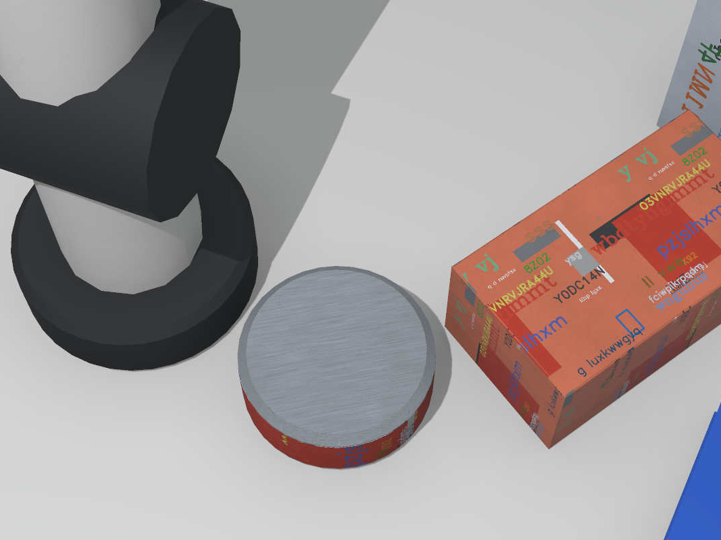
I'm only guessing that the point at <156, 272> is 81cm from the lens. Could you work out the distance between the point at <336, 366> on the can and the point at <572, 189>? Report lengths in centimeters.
12.8
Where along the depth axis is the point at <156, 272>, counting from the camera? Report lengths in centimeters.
60
